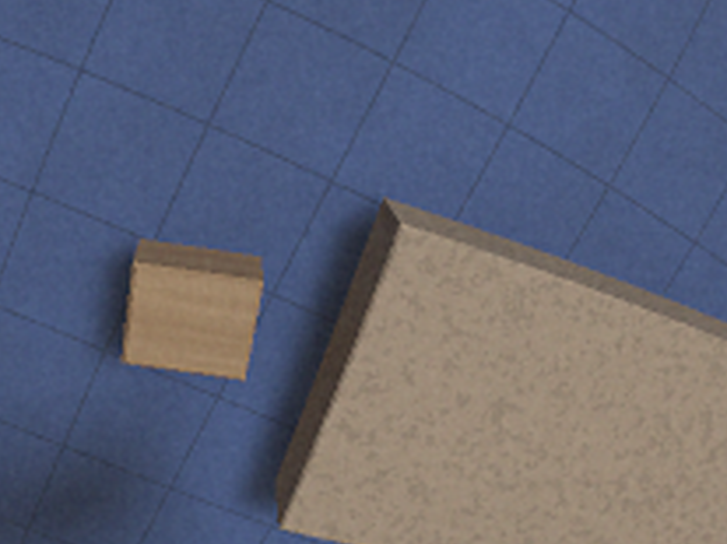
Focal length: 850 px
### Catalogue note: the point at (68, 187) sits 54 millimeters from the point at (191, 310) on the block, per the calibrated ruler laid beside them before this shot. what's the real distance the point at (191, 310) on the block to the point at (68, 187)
According to the information above, 54 millimeters.

